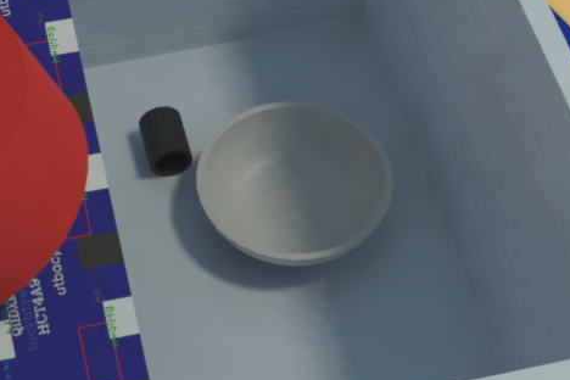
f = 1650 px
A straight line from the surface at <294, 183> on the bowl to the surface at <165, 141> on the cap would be 6 cm long.
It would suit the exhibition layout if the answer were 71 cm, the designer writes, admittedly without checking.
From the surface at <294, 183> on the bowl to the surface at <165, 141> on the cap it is 6 cm.
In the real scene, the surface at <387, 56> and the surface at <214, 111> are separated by 8 cm, point to point.
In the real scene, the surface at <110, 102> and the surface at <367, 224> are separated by 14 cm, point to point.
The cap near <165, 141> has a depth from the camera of 71 cm.
